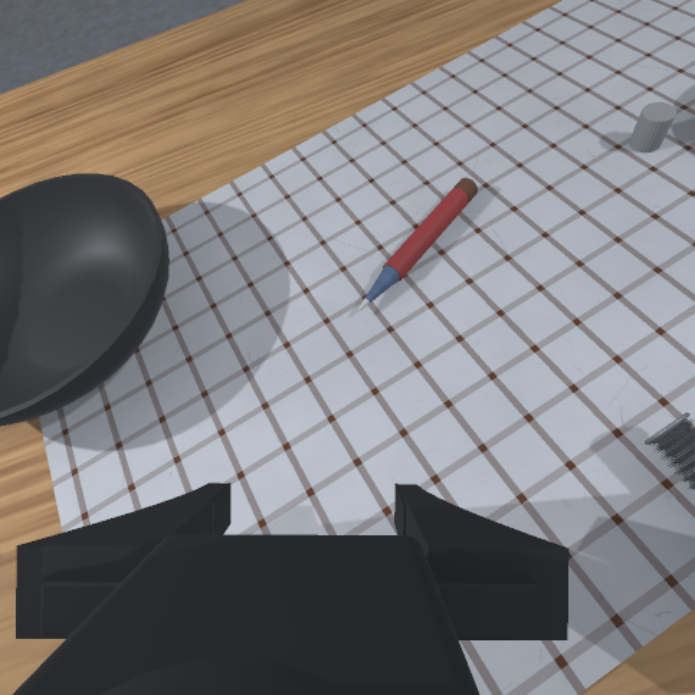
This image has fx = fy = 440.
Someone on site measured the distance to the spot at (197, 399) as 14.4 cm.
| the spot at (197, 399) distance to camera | 14.4 cm. |
